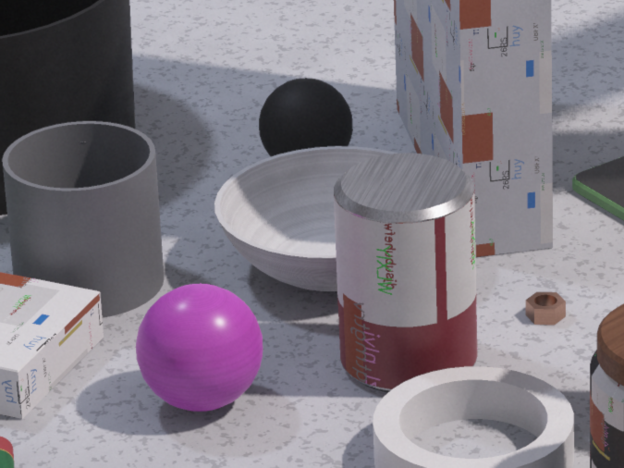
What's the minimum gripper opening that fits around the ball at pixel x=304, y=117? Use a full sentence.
For the ball at pixel x=304, y=117, the width is 0.05 m.
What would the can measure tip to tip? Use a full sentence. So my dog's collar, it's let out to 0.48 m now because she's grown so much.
Along its longest axis, the can measures 0.12 m.
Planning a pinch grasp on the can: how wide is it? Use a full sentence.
The can has a width of 0.07 m.
